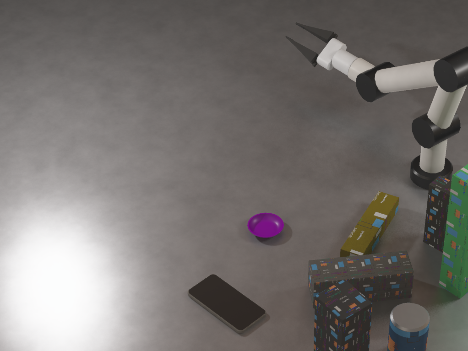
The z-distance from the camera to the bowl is 2.57 m.
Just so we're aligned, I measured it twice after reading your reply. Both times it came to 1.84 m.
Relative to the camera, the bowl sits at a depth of 1.84 m.
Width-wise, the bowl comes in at 0.06 m.
